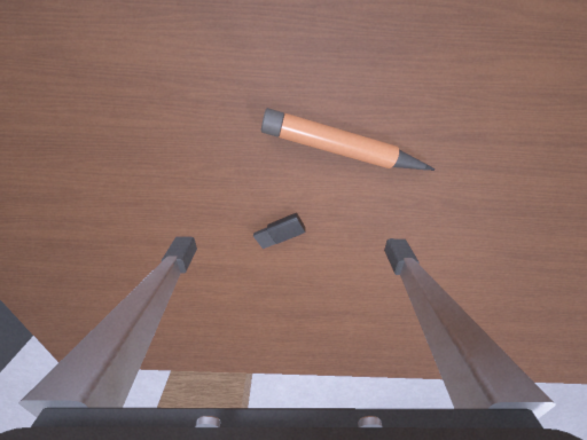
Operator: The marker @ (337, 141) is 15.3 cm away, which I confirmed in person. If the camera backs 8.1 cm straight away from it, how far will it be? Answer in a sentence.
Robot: It works out to 23.4 cm.
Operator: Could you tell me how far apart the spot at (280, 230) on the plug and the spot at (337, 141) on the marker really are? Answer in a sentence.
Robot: It comes to 7.9 cm.
